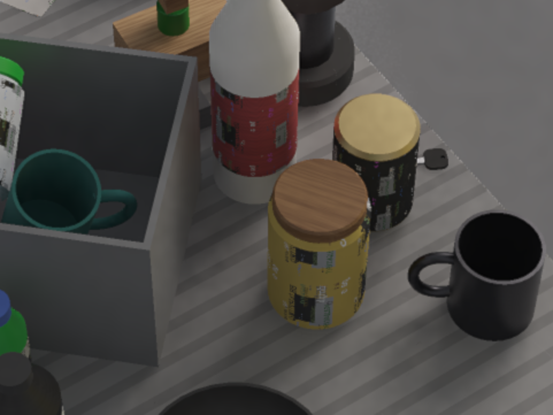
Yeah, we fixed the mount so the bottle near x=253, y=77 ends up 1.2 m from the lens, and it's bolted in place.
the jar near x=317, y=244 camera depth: 1.16 m
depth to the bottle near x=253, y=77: 1.2 m
